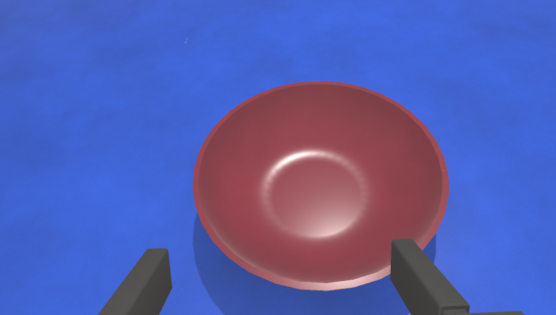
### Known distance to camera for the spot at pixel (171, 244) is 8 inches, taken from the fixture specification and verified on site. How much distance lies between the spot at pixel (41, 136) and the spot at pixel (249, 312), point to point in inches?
8.1

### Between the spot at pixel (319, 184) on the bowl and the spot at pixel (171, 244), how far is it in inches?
3.6

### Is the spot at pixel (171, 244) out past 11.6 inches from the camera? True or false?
False.

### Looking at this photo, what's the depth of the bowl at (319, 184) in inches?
8.5

